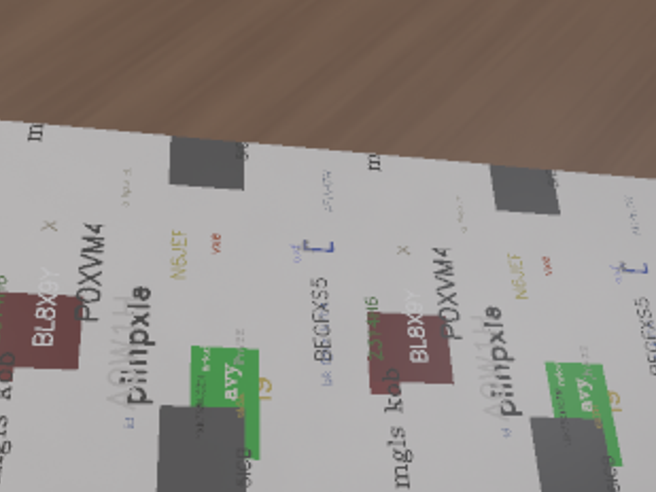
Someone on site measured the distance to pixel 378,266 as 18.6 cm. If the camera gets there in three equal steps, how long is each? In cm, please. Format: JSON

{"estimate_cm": 6.2}

